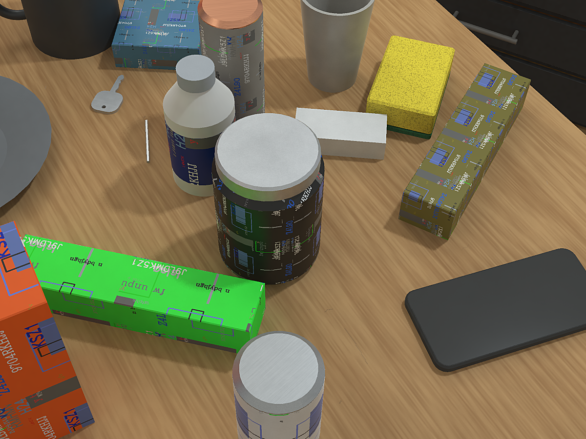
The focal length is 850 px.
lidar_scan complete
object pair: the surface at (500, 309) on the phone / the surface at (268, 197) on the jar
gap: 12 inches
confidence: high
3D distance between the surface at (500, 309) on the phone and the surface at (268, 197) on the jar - 12 inches
